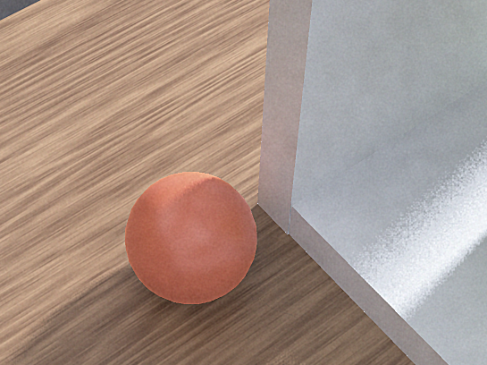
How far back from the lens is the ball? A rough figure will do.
The z-distance from the camera to the ball is 29 cm.
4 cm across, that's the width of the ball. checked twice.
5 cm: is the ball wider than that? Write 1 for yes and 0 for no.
0
